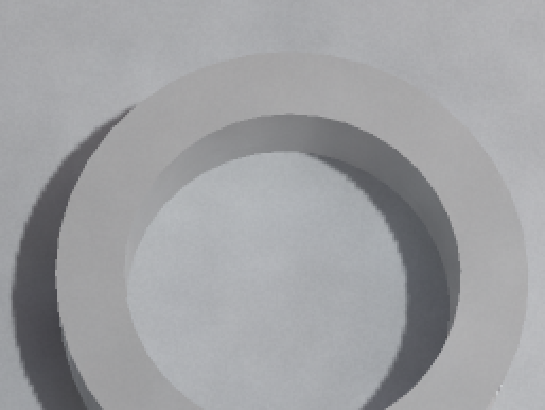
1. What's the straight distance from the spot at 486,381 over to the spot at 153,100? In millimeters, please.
Around 100 mm
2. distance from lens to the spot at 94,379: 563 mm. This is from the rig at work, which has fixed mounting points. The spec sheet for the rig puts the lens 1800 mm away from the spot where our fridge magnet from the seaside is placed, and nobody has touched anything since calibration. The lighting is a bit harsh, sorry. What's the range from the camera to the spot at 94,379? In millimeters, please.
563 mm
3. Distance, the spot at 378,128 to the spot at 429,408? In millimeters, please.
Around 67 mm
